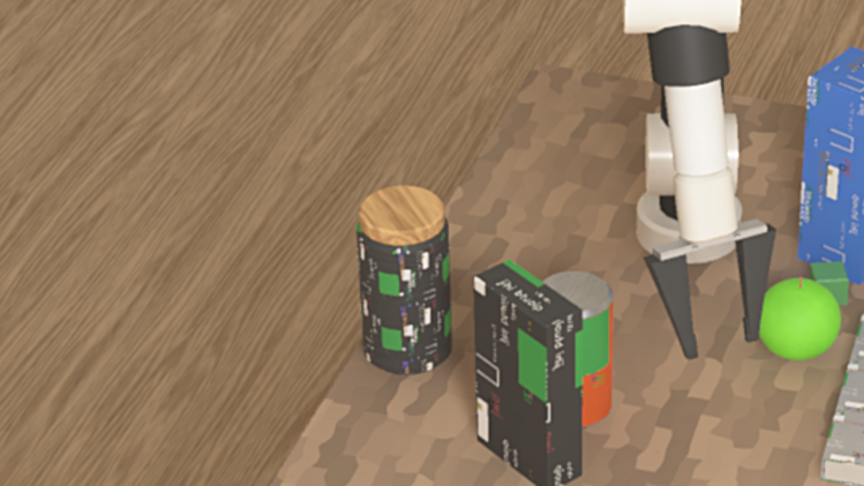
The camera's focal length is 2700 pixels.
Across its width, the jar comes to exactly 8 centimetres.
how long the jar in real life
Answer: 17 centimetres.
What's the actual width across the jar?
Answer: 8 centimetres.
